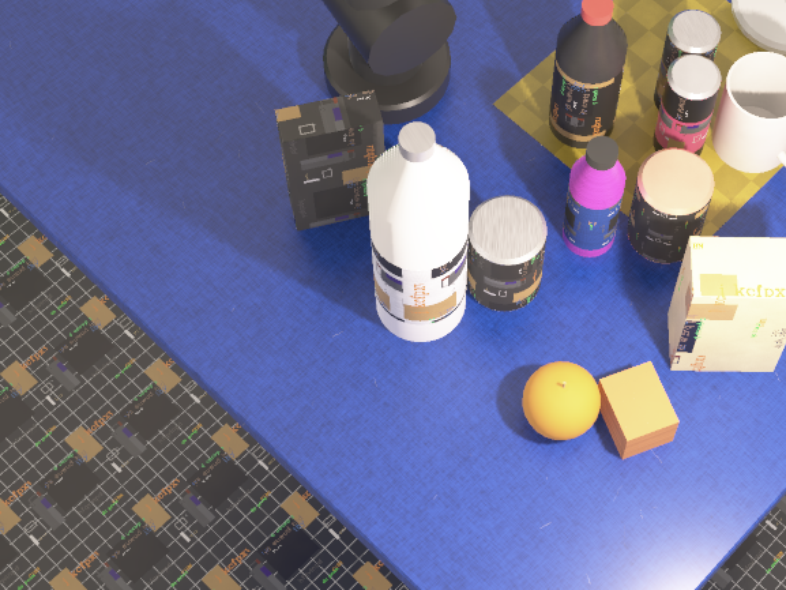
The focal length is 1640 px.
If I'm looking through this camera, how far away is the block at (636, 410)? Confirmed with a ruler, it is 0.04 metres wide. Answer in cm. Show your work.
Real size = 4.0 cm (from the question)
Opposite edges: (607, 422), (667, 396)
Size in pixels = sqrt((667 - 607)^2 + (422 - 396)^2) = 65 px
Depth = focal length * real size / size in pixels = 1640 * 4.0 / 65 = 100.9 cm
